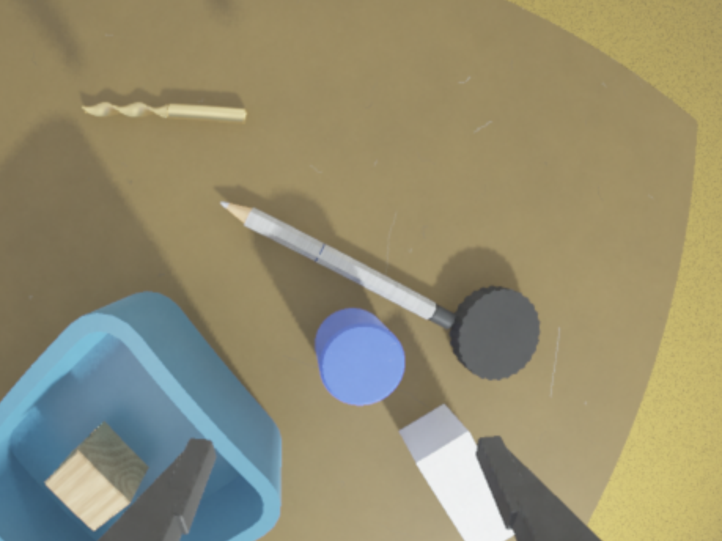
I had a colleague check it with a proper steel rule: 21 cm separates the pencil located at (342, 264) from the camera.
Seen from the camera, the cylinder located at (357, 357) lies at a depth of 18 cm.
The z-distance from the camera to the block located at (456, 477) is 20 cm.
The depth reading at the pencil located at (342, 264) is 21 cm.
